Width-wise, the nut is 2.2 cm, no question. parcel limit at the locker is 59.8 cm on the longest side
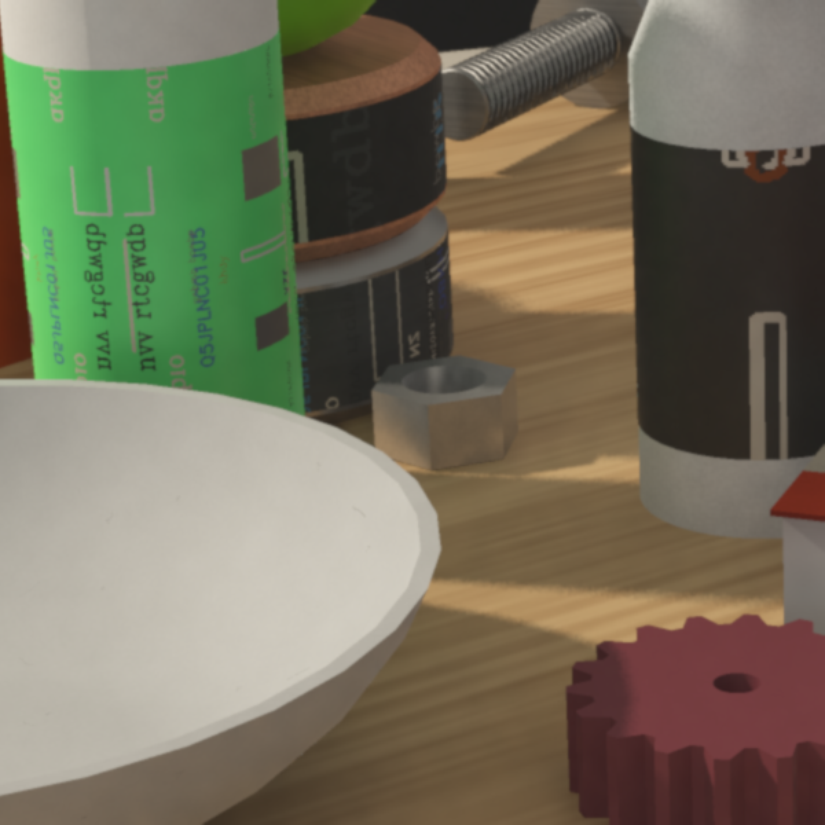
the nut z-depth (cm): 45.4
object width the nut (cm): 2.2
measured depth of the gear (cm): 33.9
